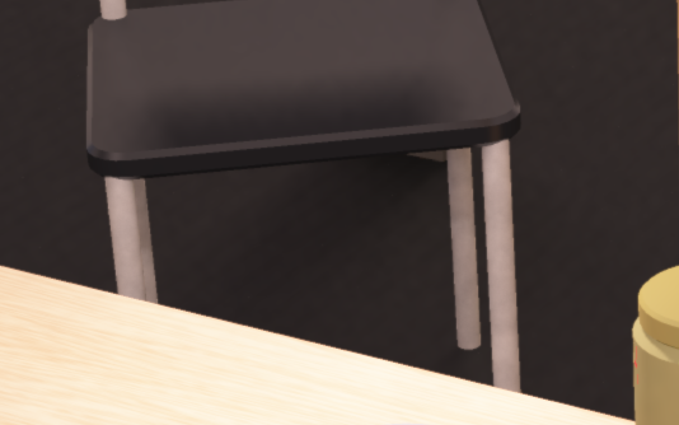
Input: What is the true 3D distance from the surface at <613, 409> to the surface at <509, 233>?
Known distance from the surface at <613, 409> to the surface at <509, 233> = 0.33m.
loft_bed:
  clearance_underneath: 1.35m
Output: 0.33m
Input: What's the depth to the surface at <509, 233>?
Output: about 2.24m
